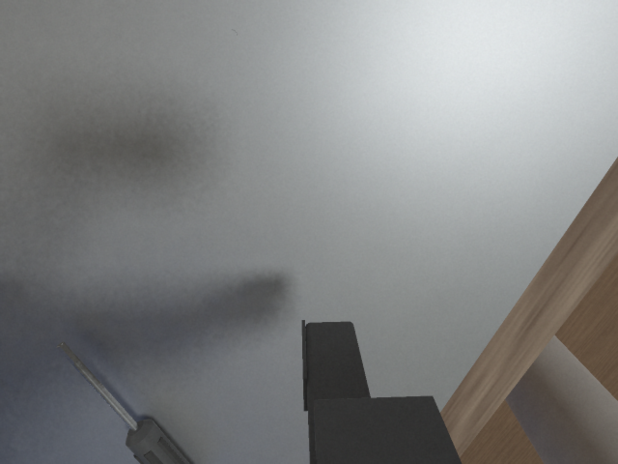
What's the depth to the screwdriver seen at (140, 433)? 6.5 inches
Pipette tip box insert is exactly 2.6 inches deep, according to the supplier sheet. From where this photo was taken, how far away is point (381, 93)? 4.7 inches
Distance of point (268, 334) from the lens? 6.2 inches
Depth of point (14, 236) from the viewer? 5.5 inches
